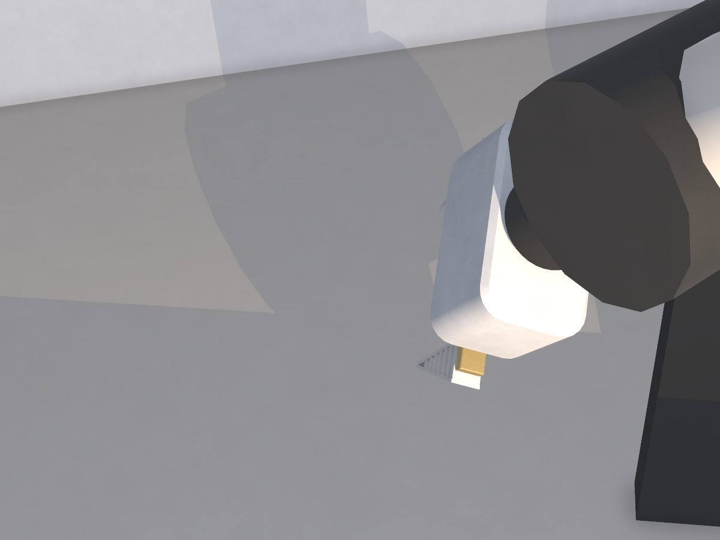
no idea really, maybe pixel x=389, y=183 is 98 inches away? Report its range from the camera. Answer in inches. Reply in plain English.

Relative to the camera, pixel x=389, y=183 sits at a depth of 113 inches.

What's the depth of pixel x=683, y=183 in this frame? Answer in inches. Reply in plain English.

Pixel x=683, y=183 sits 19 inches from the camera.

